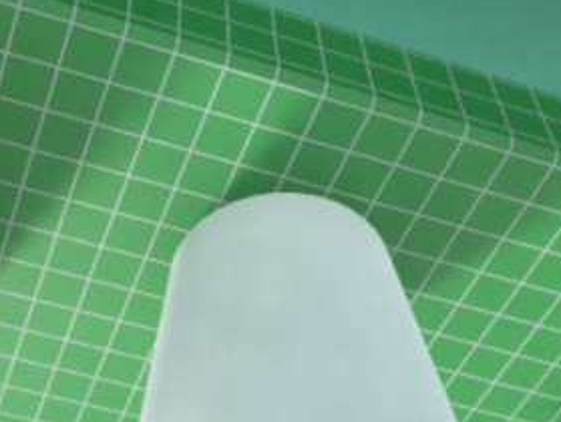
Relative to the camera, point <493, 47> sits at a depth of 48.5 in.
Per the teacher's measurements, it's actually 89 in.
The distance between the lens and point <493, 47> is 89 in.
